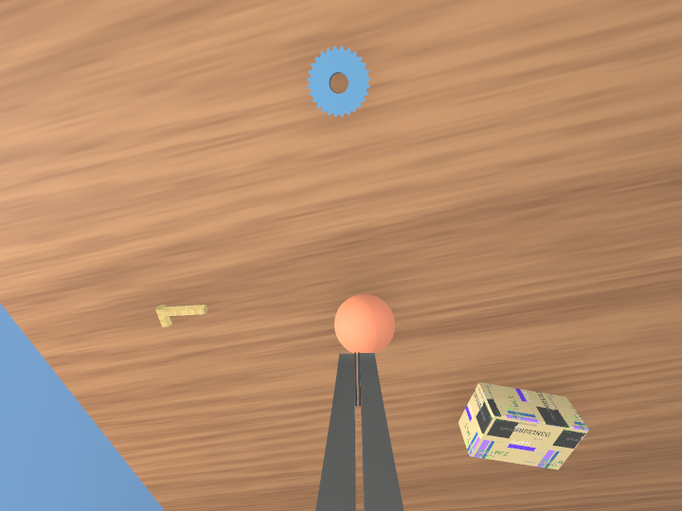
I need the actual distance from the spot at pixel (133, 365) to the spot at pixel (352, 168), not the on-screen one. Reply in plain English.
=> About 25 centimetres apart.
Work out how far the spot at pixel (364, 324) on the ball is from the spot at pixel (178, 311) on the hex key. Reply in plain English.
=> My estimate is 14 centimetres.
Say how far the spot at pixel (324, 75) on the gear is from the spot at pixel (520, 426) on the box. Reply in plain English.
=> About 29 centimetres, straight-line.
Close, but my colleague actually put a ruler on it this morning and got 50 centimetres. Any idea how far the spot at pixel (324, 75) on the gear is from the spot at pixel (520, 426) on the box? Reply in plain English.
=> I get 50 centimetres.
